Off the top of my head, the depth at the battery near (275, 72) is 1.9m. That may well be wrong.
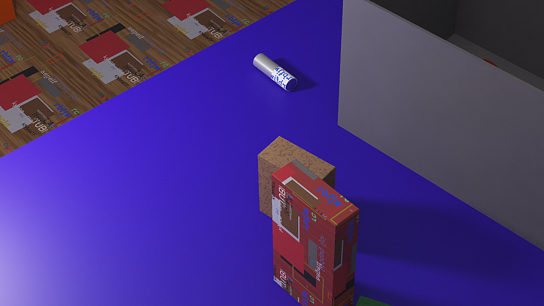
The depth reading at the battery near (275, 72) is 1.388m.
